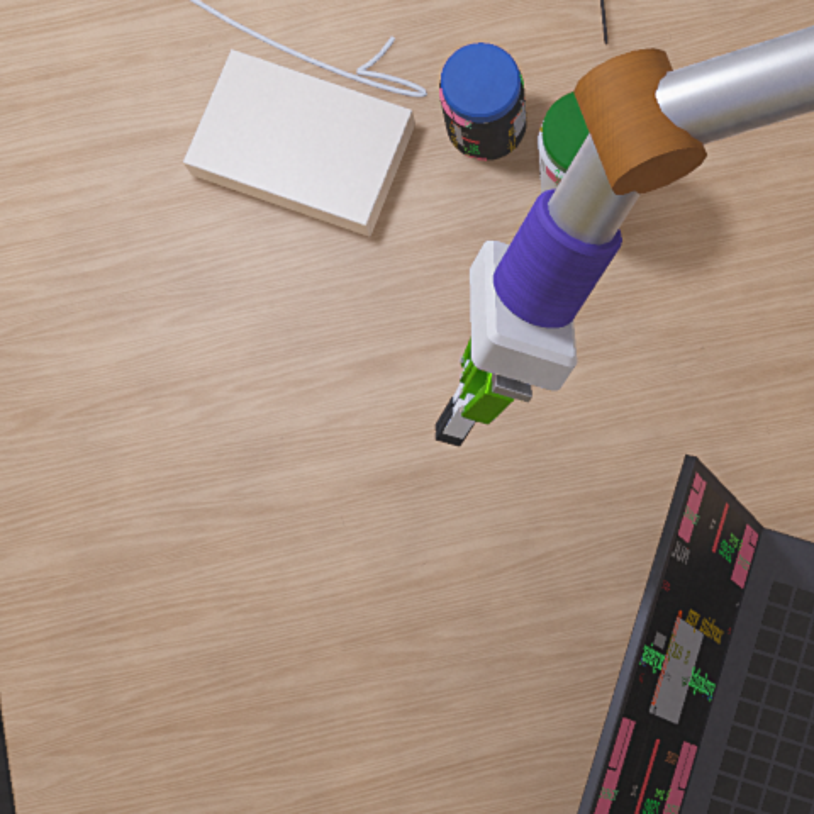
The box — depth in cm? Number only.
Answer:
129
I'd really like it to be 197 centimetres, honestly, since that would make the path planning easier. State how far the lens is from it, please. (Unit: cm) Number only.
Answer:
129
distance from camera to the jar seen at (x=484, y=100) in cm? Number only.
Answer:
122
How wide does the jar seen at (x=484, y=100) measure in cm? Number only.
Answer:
7
